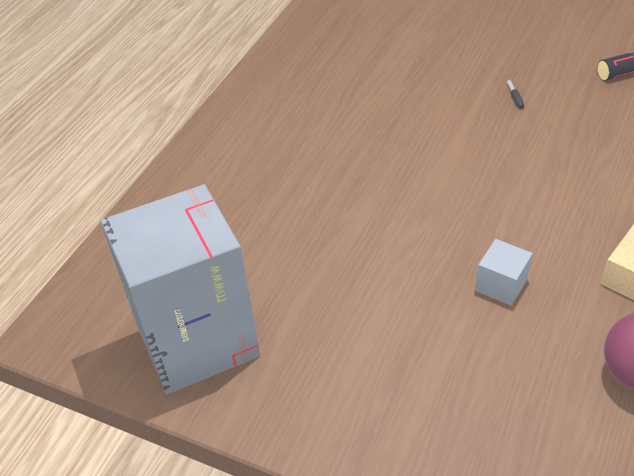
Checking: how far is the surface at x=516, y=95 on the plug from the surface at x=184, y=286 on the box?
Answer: 42.3 centimeters
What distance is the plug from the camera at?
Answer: 80.5 centimeters
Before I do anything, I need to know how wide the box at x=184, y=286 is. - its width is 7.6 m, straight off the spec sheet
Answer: 7.6 m can't be right. It looks like about 7.6 centimeters.
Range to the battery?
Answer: 81.8 centimeters
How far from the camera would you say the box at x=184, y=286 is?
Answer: 53.4 centimeters
